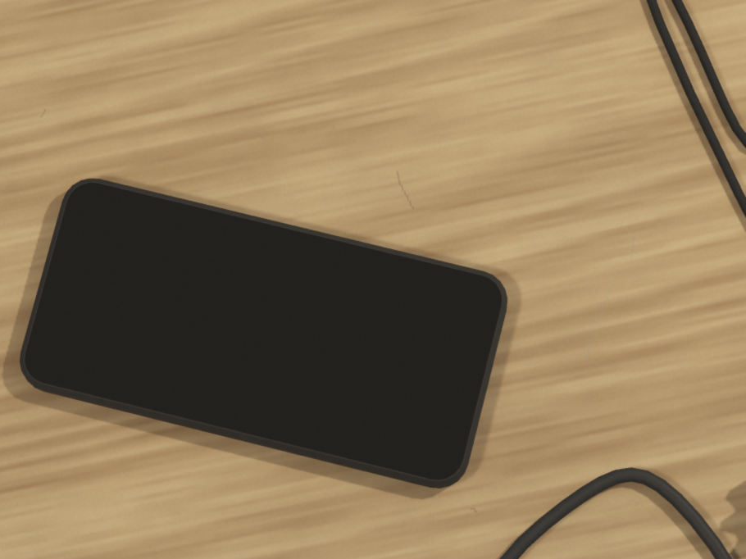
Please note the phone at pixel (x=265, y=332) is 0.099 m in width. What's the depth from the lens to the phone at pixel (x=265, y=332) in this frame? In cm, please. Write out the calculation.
Real size: about 9.9 cm (as stated)
Opposite edges: (236, 438), (290, 224)
Size in the image = sqrt((290 - 236)^2 + (438 - 224)^2) = 221 px
Focal length: about 3120 px
Depth = focal length * real size / size in the image = 3120 * 9.9 / 221 = 139.8 cm
